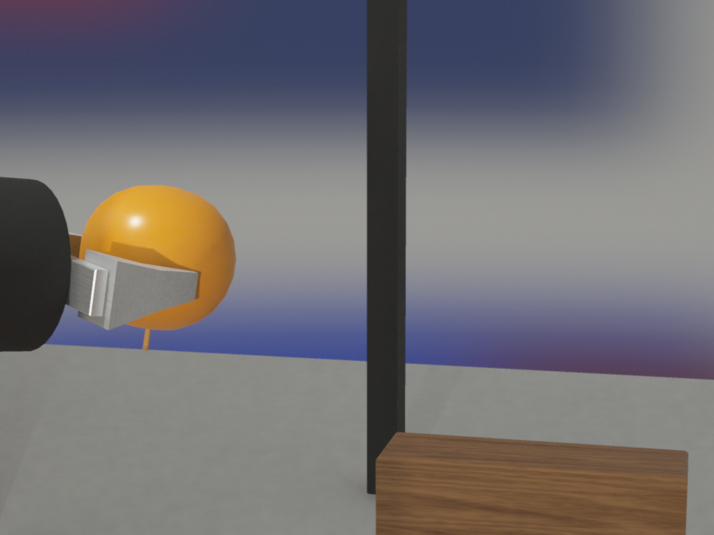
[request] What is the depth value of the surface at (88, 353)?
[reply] The camera is 4.949 meters from the surface at (88, 353).
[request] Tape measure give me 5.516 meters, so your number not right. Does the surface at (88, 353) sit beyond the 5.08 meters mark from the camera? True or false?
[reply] True.
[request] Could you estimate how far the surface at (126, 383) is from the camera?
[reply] The depth is 5.054 meters.
